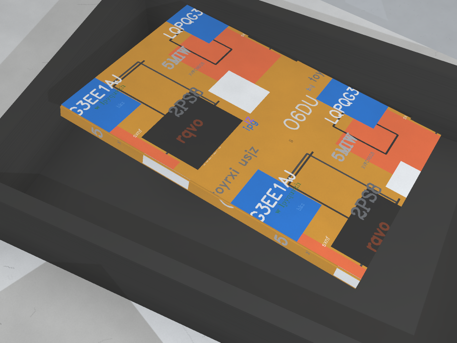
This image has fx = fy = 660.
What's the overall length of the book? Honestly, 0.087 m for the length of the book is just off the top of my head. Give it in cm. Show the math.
Depth ≈ 47.4 cm
Edges: (122, 56), (398, 211)
Span in the image = √((398 - 122)² + (211 - 56)²) = 317 px
Actual span = depth · span in the image / focal length = 47.4 · 317 / 660 = 22.8 cm
